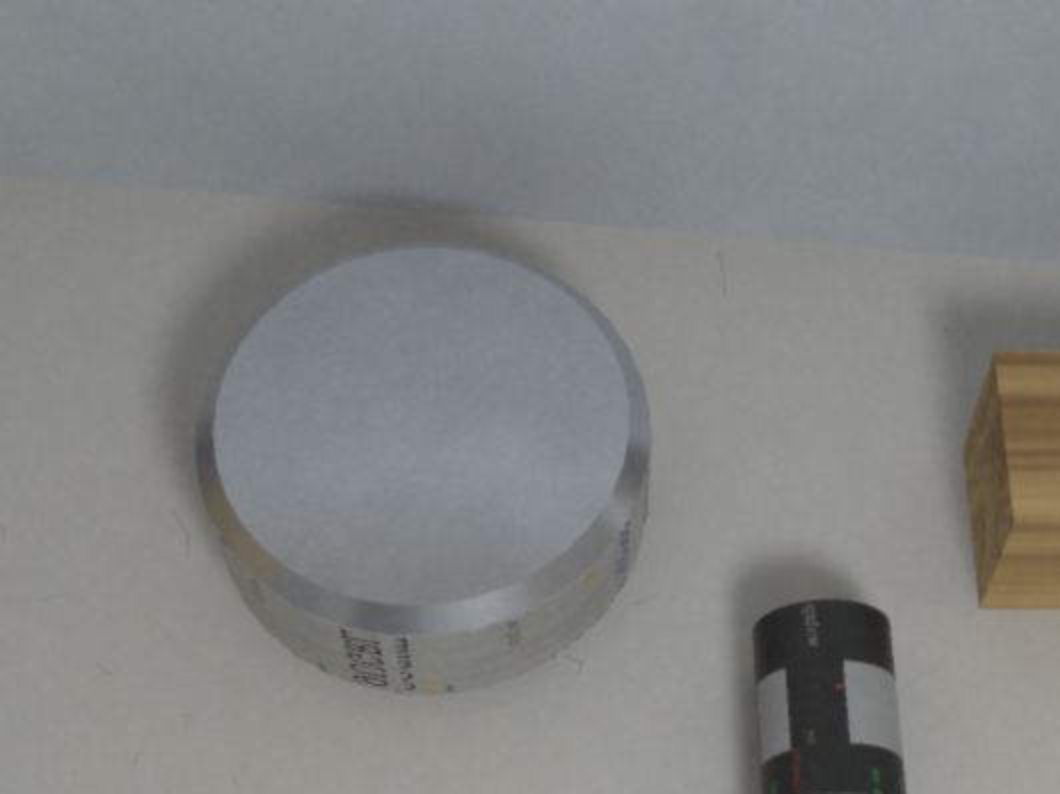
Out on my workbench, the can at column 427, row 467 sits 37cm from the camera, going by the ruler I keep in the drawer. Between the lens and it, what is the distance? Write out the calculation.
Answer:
Depth ≈ 37.0 cm (from the question)
No estimate is needed, so the answer is 37.0 cm.
